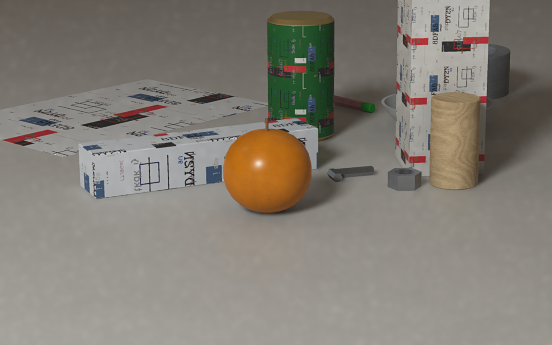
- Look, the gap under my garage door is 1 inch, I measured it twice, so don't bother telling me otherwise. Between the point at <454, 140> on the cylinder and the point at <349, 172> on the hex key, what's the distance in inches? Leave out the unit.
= 4.1
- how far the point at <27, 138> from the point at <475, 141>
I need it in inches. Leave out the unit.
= 18.2
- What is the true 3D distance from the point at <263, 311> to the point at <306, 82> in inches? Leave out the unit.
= 17.8
